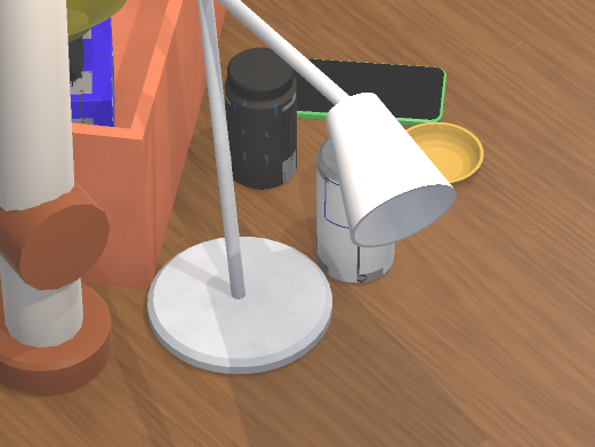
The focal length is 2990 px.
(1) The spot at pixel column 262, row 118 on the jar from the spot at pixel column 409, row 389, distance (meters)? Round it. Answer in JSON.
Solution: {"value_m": 0.3}
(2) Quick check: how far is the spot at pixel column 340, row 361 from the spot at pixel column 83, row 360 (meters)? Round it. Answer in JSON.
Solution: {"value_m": 0.2}
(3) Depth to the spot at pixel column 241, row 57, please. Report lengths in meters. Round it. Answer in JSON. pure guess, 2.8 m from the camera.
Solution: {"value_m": 2.6}
